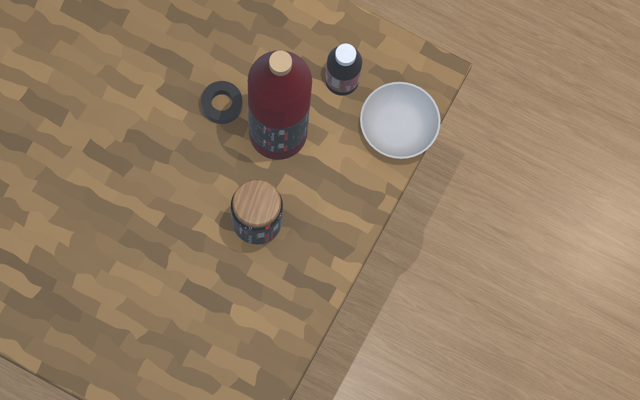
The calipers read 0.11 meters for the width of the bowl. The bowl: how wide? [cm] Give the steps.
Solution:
Actual span = 11.0 cm (your figure)
There's nothing to calculate: the width is 11.0 cm.
